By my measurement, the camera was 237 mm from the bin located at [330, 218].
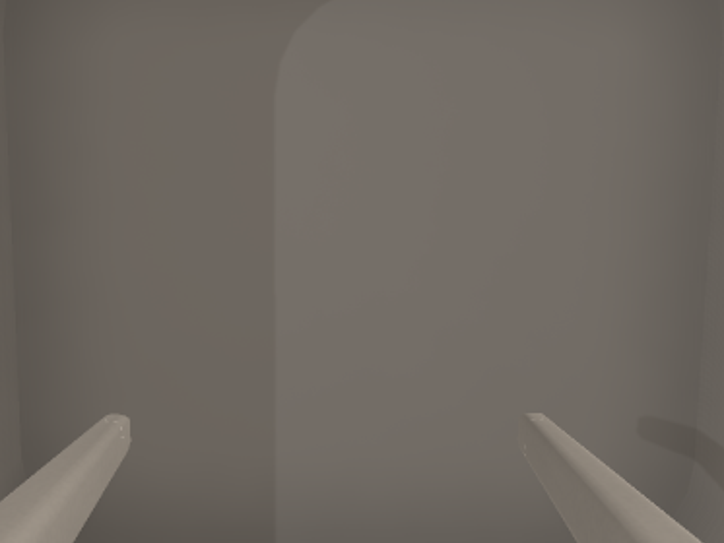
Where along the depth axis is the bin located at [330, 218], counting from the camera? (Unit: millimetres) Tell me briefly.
237 mm.

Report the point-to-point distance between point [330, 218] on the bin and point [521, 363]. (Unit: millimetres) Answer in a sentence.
It comes to 84 mm.

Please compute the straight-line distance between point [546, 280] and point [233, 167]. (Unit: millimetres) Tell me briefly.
114 mm

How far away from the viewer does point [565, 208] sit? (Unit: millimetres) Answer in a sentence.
The camera is 240 mm from point [565, 208].

